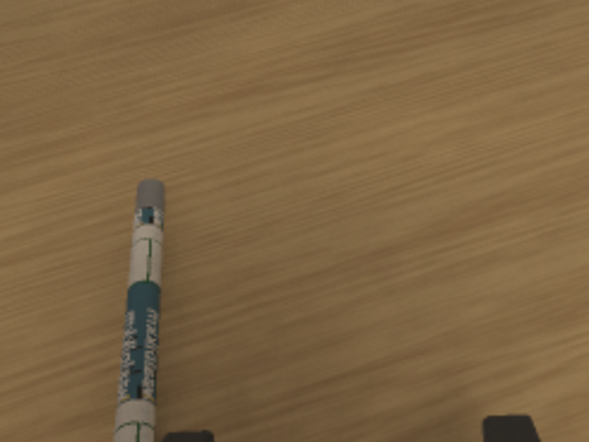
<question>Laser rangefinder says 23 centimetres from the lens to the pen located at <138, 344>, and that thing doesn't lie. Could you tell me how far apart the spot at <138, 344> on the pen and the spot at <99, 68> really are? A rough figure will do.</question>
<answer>20 centimetres</answer>
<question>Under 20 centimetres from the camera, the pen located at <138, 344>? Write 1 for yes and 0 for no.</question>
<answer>0</answer>
